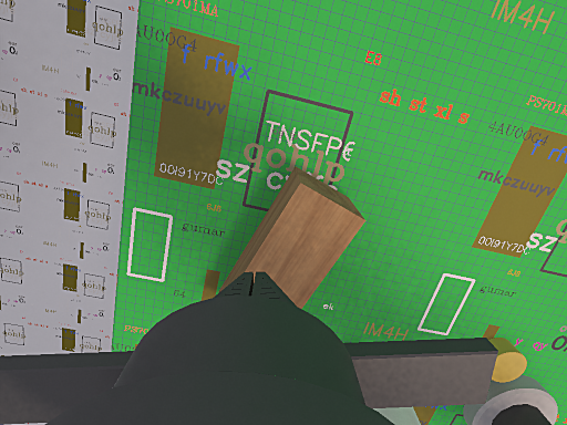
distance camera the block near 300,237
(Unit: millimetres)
Roughly 218 mm

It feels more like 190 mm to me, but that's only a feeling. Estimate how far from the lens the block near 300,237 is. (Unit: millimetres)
Roughly 218 mm

